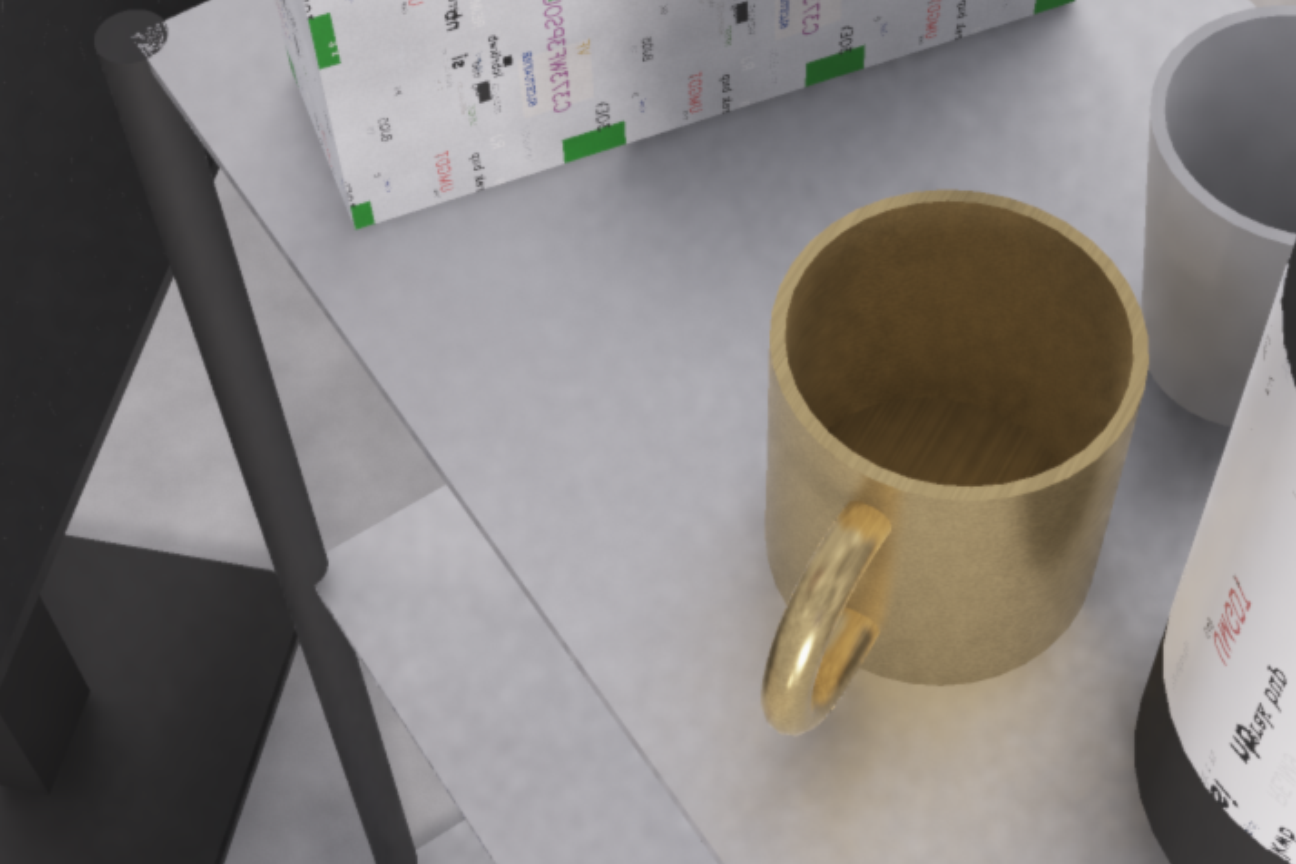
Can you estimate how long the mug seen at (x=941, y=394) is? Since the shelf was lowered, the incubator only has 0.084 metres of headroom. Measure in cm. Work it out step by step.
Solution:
Depth ≈ 45.9 cm
Edges: (951, 683), (962, 191)
Apparent size = √((962 - 951)² + (683 - 191)²) = 492 px
Focal length ≈ 2210 px
Actual size = depth · apparent size / focal length = 45.9 · 492 / 2210 = 10.2 cm
